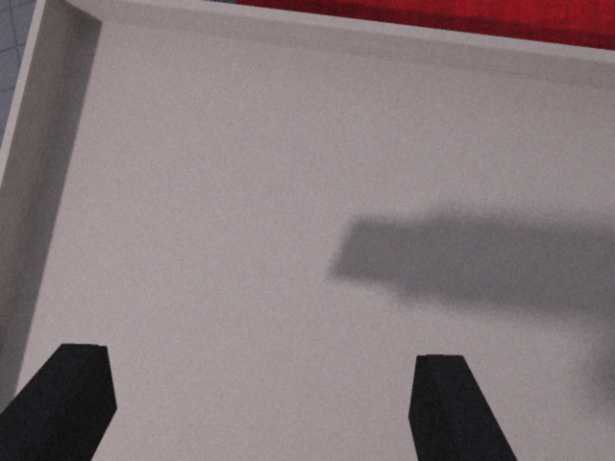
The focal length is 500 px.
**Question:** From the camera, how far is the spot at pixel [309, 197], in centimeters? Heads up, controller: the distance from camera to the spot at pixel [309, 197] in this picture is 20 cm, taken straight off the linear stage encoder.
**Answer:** 20 cm

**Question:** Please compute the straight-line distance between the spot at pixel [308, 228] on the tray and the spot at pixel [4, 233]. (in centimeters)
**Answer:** around 12 cm

